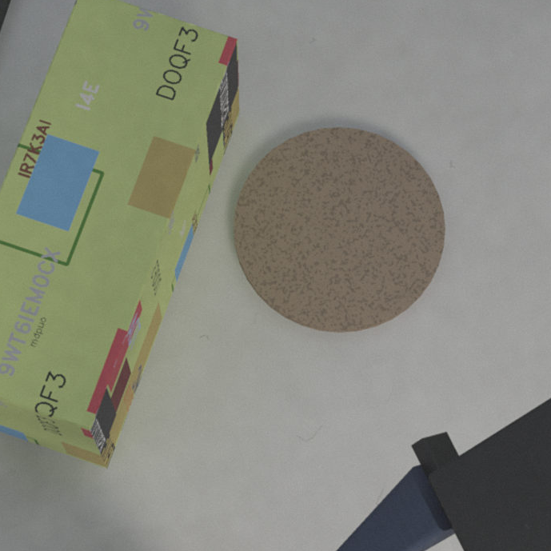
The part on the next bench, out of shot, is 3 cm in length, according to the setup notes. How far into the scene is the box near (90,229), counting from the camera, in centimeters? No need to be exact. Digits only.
74
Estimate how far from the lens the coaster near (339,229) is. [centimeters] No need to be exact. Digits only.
83
